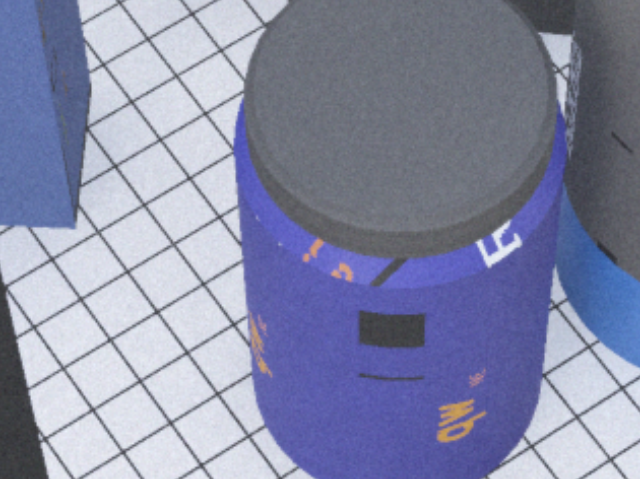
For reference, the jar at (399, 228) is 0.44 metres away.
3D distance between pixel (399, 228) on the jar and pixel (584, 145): 0.066 metres
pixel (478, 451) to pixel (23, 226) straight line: 0.097 metres
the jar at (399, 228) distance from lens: 0.44 metres
